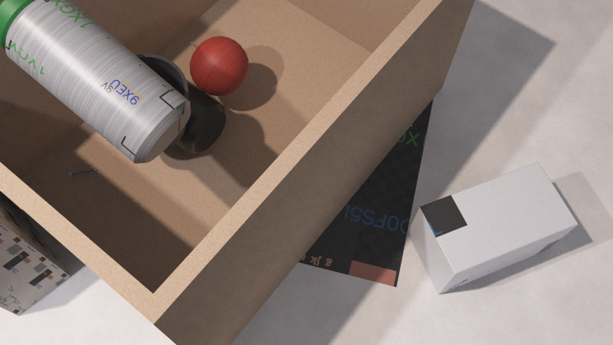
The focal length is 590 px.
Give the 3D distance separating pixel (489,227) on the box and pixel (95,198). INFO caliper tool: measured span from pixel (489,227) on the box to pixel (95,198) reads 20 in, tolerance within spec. 20 in
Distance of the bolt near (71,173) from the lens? That's 31.7 in.
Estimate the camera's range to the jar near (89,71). Depth: 21.9 in.
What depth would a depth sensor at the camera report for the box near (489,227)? The camera is 27 in from the box near (489,227).
